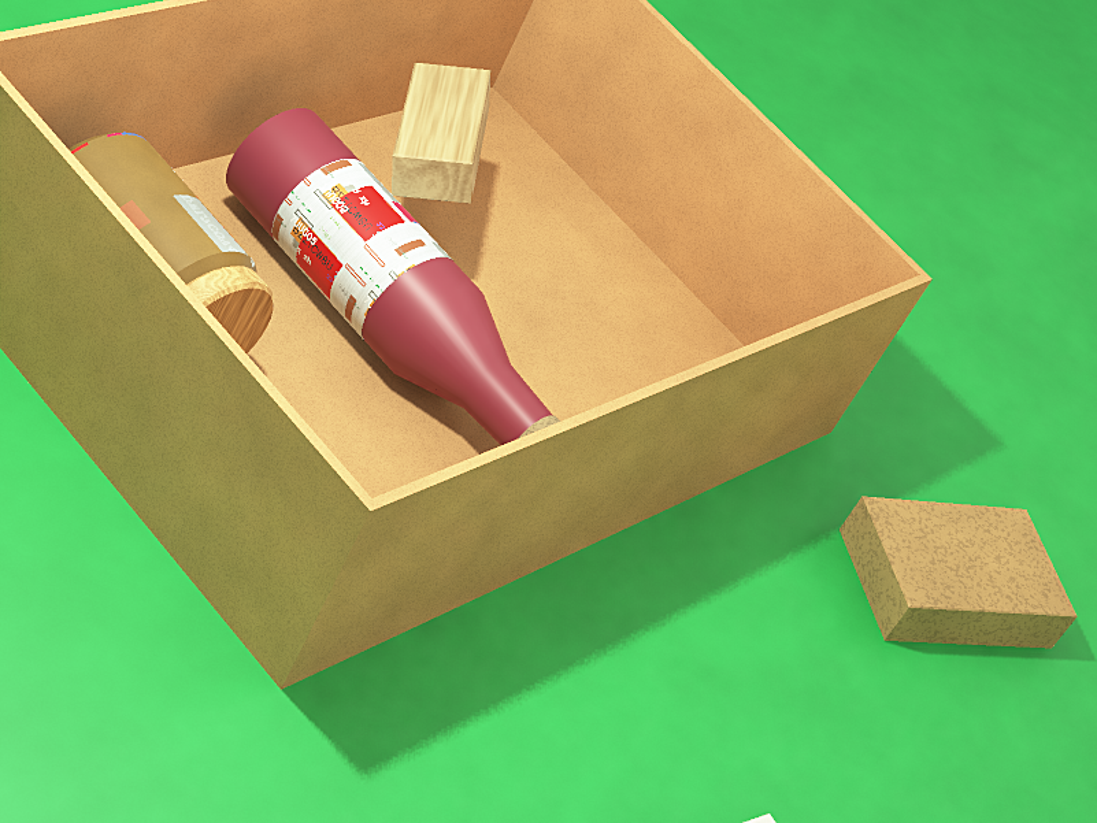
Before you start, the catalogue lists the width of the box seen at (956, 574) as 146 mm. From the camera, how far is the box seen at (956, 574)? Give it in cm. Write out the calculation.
Physical size = 14.6 cm (as stated)
Edge pixels: (855, 567), (1059, 580)
Size in the image = √((1059 − 855)² + (580 − 567)²) = 204 px
Focal length ≈ 2430 px
Distance = focal length × physical size ÷ size in the image = 2430 × 14.6 ÷ 204 = 173.9 cm
